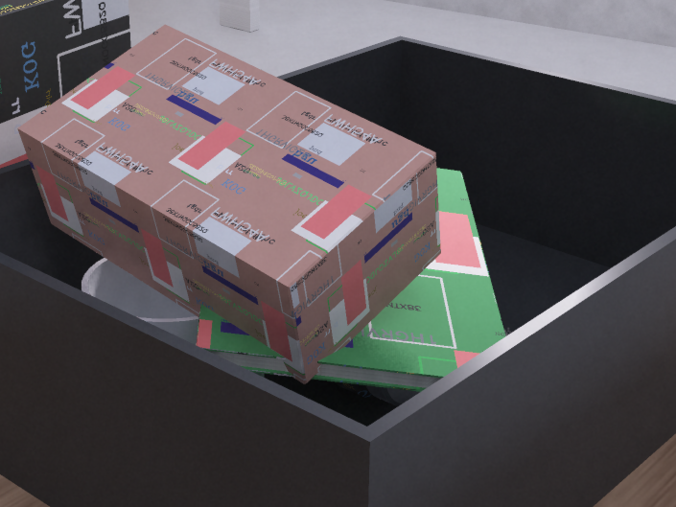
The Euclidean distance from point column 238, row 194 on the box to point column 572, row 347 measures 15.5 centimeters.
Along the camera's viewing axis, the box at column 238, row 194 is 55 centimeters out.
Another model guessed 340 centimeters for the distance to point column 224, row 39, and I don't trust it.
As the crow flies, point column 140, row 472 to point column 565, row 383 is 18.1 centimeters.
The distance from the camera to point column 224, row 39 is 356.1 centimeters.
